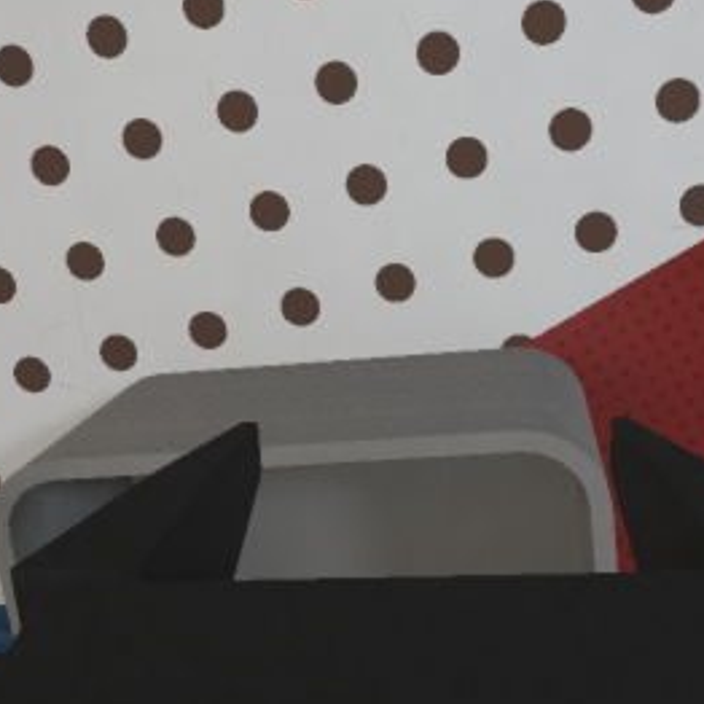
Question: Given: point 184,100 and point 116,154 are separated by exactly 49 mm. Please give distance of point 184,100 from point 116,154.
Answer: 49 mm

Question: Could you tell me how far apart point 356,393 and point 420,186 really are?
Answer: 111 mm

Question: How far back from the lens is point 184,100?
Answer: 373 mm

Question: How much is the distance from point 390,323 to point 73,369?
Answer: 188 mm

